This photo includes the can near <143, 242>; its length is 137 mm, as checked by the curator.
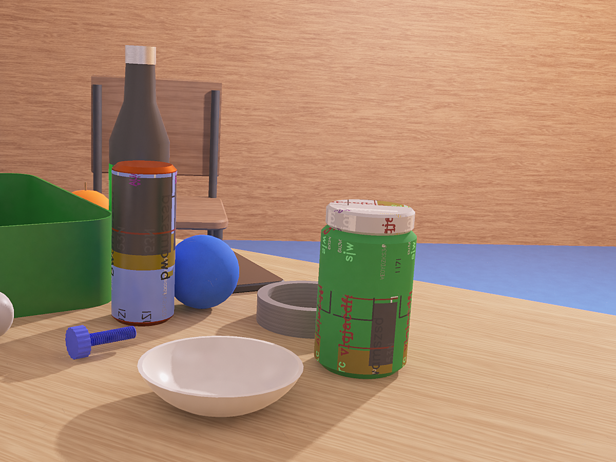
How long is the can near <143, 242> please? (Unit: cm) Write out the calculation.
True span = 13.7 cm, as given
There's nothing to calculate: the length is 13.7 cm.
